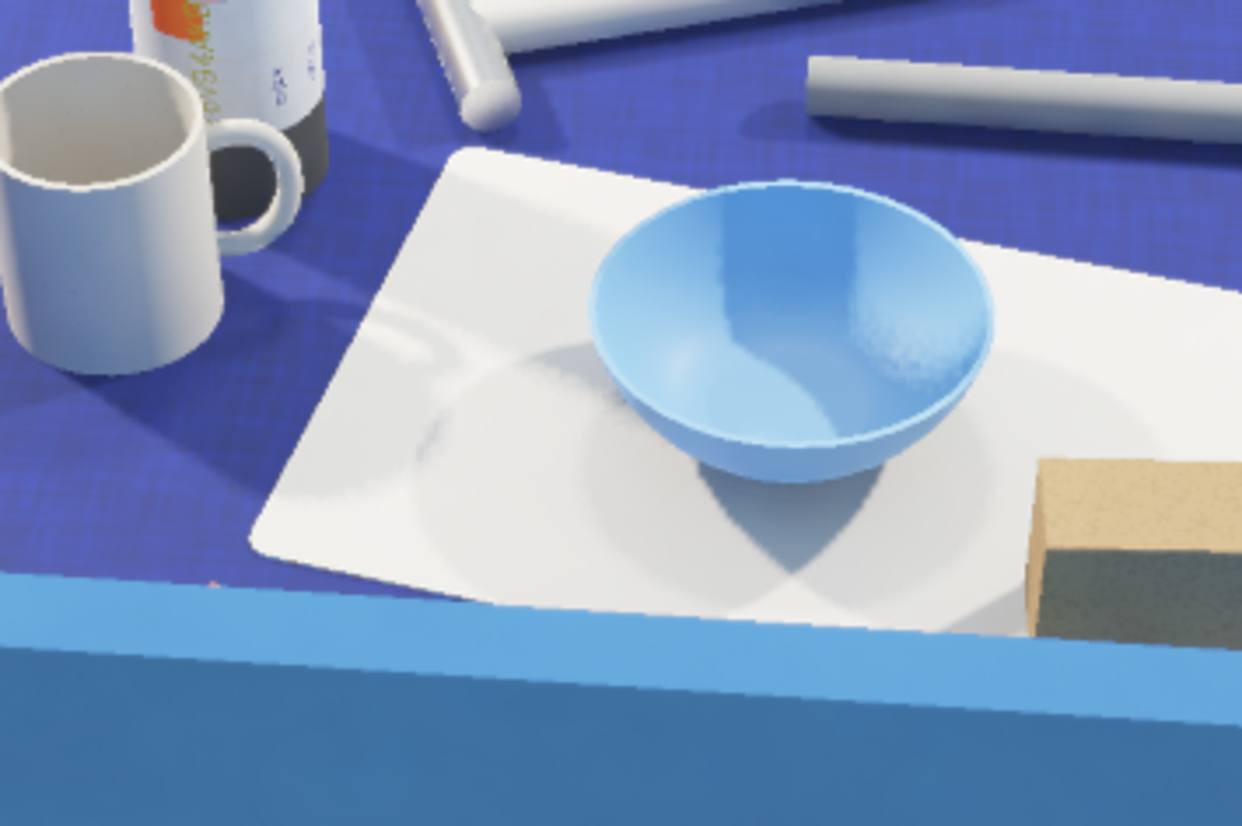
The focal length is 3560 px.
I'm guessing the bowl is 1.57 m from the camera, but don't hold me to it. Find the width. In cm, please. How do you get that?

Depth ≈ 138.4 cm
Endpoints: (593, 332), (991, 332)
Size in the image = 991 − 593 = 398 px
Actual size = depth × size in the image ÷ focal length = 138.4 × 398 ÷ 3560 = 15.5 cm
